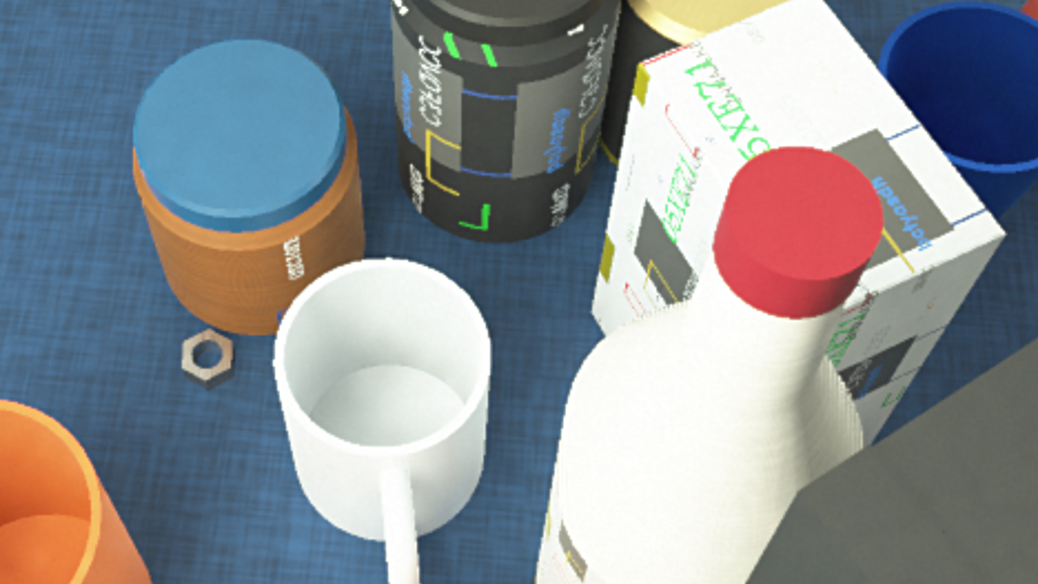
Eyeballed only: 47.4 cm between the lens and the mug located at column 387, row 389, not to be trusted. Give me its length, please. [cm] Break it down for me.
Distance from the camera: about 55.8 cm
Edge pixels: (382, 260), (382, 540)
Apparent size = 540 - 260 = 280 px
Focal length: about 1560 px
Physical size = distance from the camera * apparent size / focal length = 55.8 * 280 / 1560 = 10.0 cm
